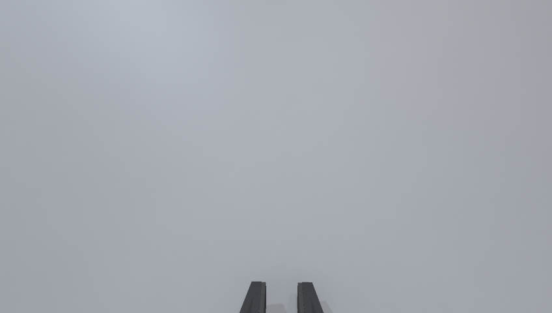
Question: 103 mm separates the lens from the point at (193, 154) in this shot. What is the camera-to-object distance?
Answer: 103 mm

